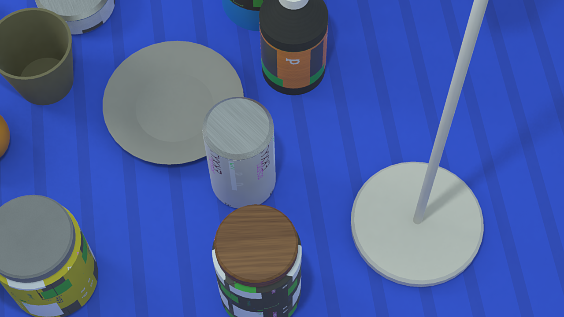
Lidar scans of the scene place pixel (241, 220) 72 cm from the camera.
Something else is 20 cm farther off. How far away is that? 92 cm
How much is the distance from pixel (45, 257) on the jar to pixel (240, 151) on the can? 16.1 cm
